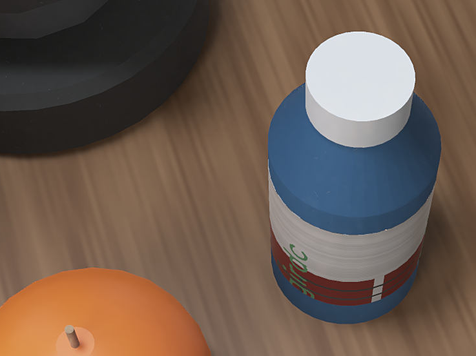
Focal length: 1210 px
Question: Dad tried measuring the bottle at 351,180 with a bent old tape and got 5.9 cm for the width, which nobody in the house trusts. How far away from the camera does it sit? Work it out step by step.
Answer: Actual size ≈ 5.0 cm
Opposite edges: (269, 178), (436, 178)
Size in the image = 436 - 269 = 167 px
Distance = focal length × actual size / size in the image = 1210 × 5.0 / 167 = 36.2 cm
